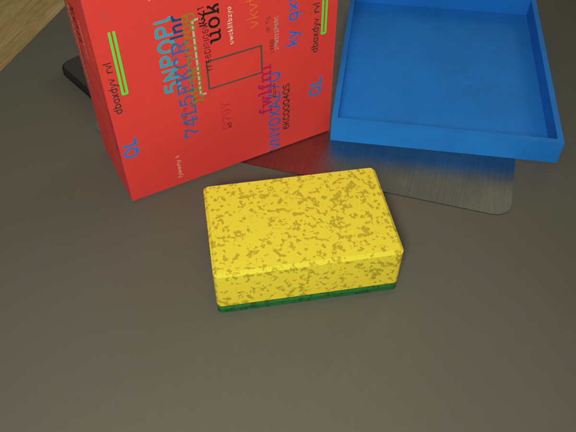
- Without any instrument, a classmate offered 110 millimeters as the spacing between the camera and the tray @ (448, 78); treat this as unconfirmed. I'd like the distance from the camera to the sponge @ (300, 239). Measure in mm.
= 379
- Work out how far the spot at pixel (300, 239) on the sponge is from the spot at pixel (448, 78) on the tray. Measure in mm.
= 237
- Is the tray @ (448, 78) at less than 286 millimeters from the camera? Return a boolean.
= False
